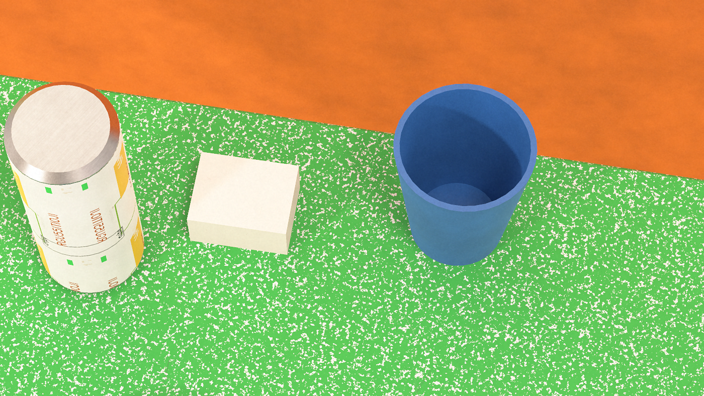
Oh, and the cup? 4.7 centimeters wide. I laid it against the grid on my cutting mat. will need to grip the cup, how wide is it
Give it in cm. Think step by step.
Actual span = 4.7 cm (given)
So the width is 4.7 cm.
